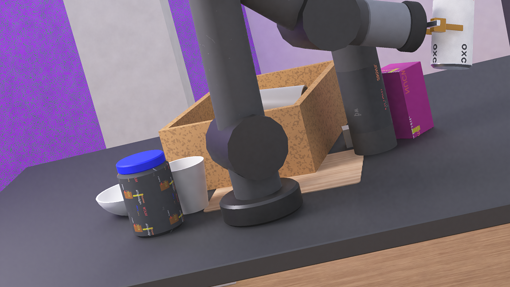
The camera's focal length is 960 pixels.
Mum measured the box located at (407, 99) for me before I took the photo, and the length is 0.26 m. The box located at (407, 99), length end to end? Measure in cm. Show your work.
Physical size ≈ 26.0 cm (given)
So the length is 26.0 cm.
